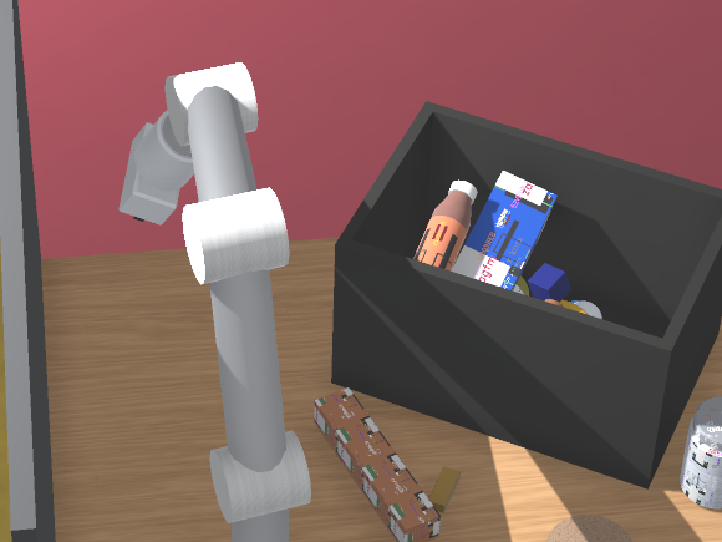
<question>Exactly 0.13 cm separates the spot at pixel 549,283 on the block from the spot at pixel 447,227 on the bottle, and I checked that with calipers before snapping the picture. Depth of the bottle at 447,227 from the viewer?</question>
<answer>2.67 metres</answer>
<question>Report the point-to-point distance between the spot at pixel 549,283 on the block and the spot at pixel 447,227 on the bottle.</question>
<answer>It looks closer to 0.13 metres, so I'd double-check that 0.13 cm.</answer>
